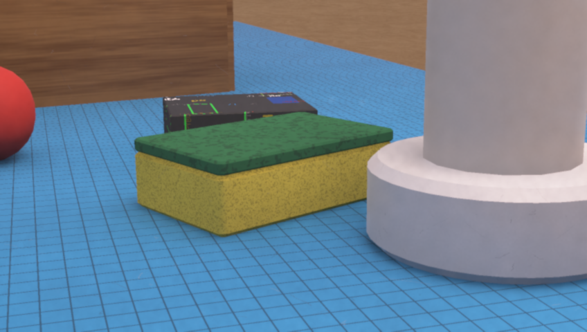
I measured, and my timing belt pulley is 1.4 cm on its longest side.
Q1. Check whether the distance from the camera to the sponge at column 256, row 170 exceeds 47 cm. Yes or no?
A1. no

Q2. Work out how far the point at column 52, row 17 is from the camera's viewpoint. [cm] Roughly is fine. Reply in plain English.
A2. The distance between the lens and the point at column 52, row 17 is 67 cm.

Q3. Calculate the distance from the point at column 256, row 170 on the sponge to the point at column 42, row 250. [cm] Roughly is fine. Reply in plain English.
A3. The 3D distance between the point at column 256, row 170 on the sponge and the point at column 42, row 250 comes to 9 cm.

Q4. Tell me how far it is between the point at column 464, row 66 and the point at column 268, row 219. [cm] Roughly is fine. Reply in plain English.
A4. Taking depth into account, the point at column 464, row 66 and the point at column 268, row 219 are 11 cm apart.

